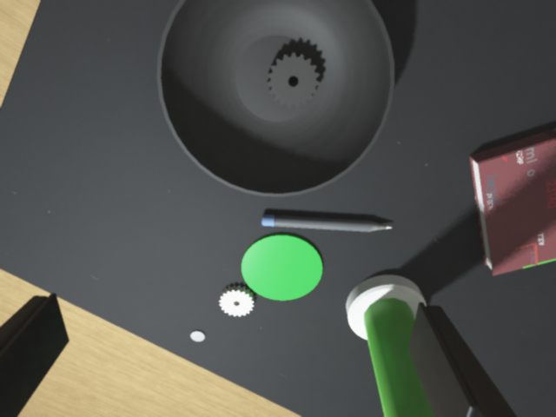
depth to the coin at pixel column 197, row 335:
48 centimetres
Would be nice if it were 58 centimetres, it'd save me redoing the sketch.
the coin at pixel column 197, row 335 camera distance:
48 centimetres
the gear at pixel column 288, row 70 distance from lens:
31 centimetres
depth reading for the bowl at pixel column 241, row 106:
34 centimetres
